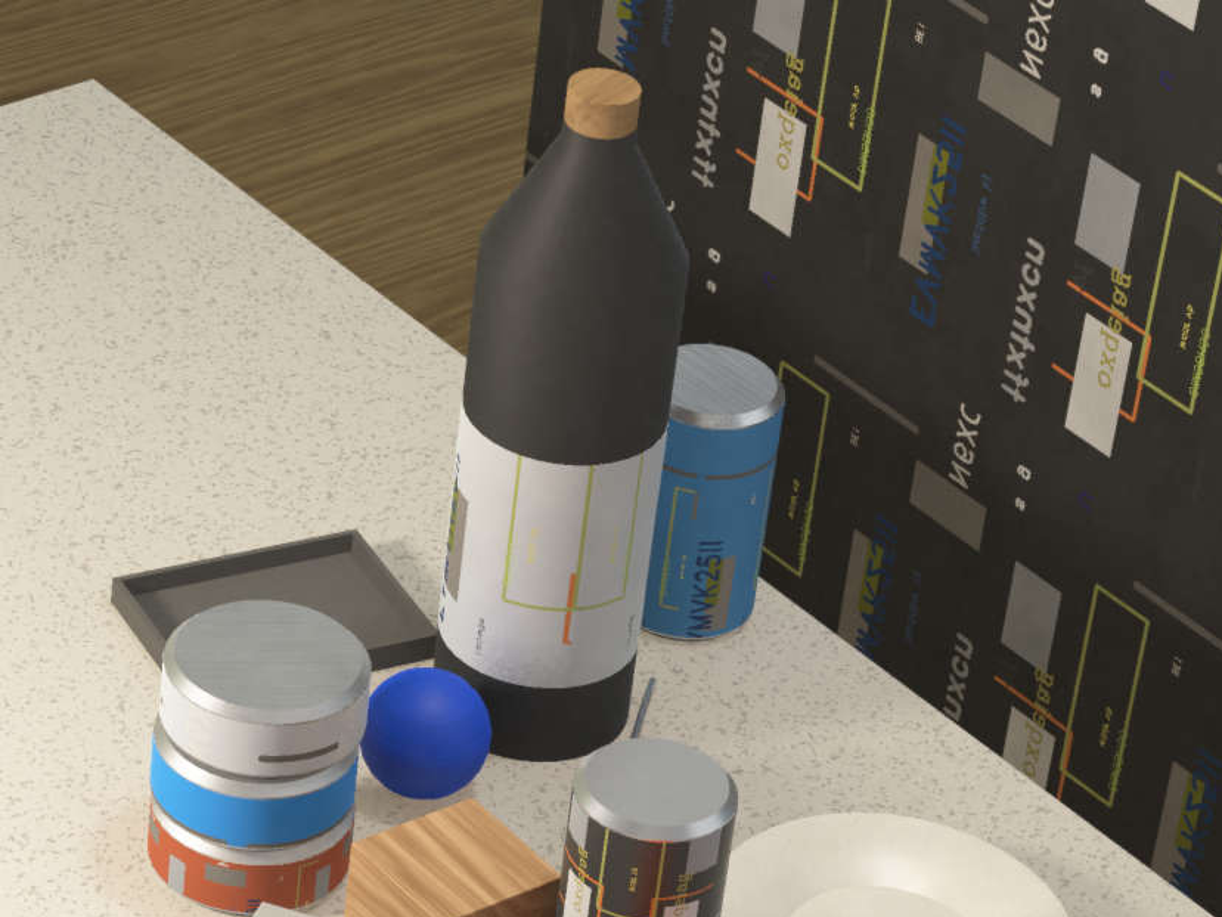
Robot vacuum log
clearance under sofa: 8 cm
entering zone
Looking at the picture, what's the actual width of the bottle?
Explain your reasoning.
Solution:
Distance ≈ 221.2 cm
Edges: (462, 403), (668, 426)
Size in pixels = √((668 - 462)² + (426 - 403)²) = 207 px
Focal length ≈ 5260 px
Real size = distance · size in pixels / focal length = 221.2 · 207 / 5260 = 8.7 cm
